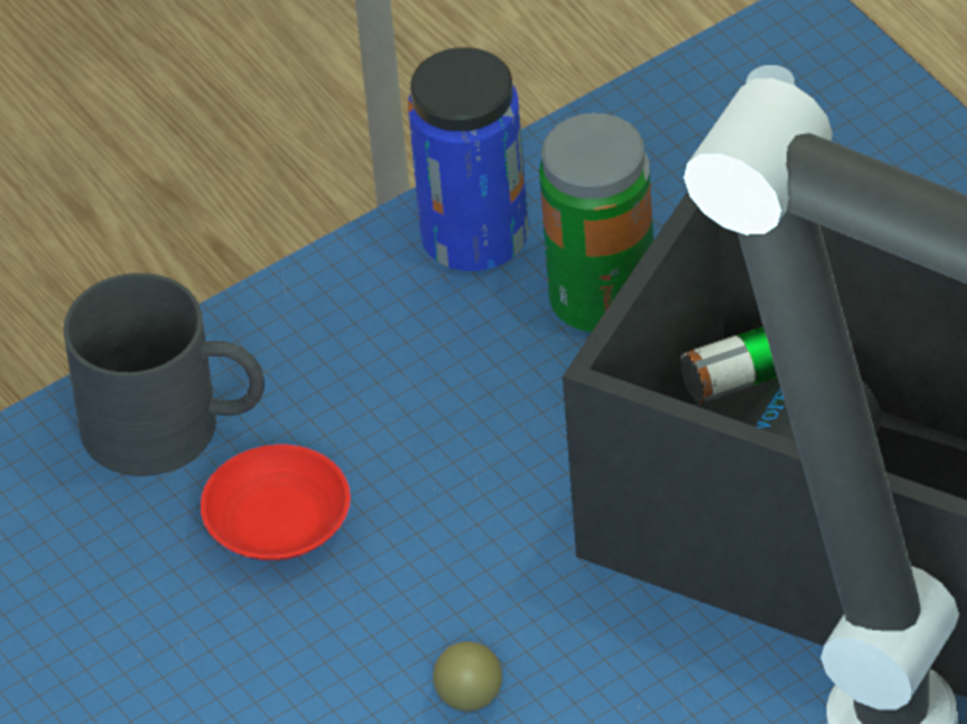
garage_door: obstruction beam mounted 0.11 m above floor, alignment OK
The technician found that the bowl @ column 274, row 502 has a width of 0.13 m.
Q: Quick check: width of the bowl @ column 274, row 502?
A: The stated value is 0.13 m.
